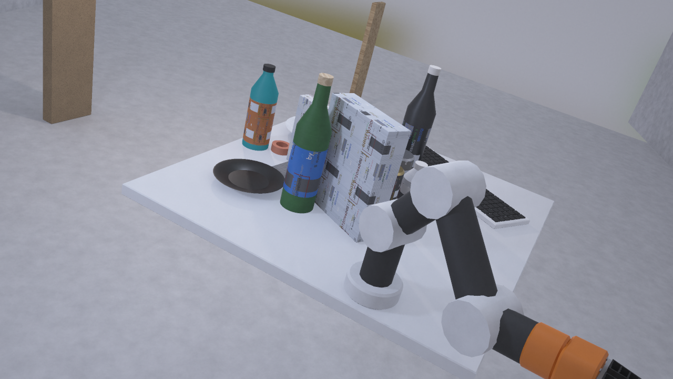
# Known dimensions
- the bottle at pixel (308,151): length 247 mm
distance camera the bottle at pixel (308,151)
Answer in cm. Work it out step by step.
True size = 24.7 cm (your figure)
Endpoints: (296, 212), (326, 73)
Size in the image = √((326 - 296)² + (212 - 73)²) = 142 px
Focal length ≈ 570 px
Depth = focal length × true size / size in the image = 570 × 24.7 / 142 = 99.1 cm
